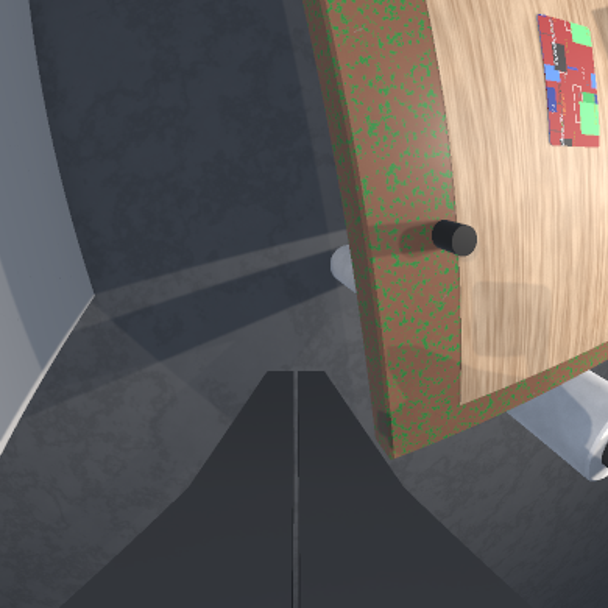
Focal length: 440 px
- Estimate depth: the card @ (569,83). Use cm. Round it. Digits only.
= 22
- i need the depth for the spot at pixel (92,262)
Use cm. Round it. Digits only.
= 85
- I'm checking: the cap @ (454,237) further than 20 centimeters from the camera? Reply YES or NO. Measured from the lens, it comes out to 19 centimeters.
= NO
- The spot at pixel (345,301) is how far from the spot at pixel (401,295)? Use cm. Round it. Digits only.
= 74
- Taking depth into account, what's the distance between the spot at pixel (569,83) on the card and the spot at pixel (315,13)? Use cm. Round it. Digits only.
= 16
